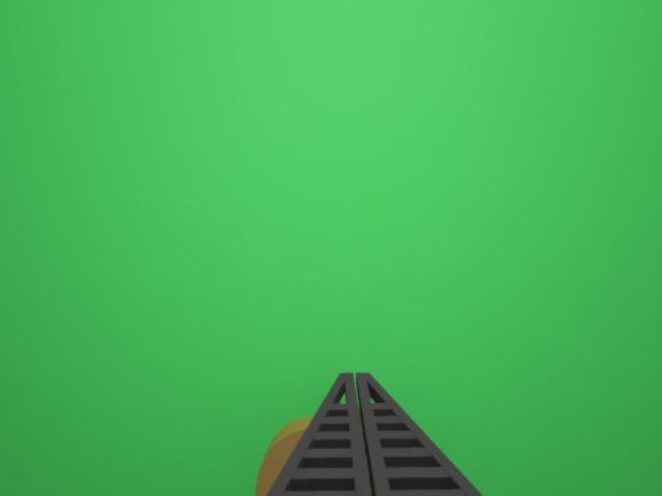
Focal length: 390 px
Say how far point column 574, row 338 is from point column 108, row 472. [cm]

18.4

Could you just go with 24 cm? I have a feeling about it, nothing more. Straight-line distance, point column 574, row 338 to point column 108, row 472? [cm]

18.4

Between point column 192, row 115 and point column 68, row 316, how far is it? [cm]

9.7

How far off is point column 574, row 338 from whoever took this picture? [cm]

15.7

